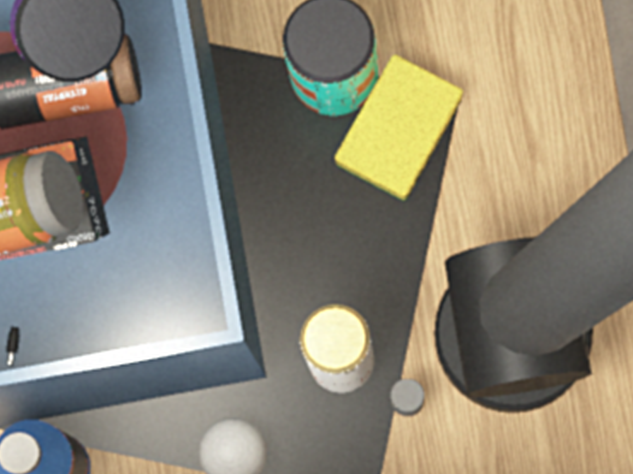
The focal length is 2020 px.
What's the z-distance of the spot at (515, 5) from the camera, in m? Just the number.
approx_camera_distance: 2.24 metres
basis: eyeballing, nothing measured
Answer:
1.72
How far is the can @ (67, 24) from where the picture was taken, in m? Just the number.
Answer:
1.56
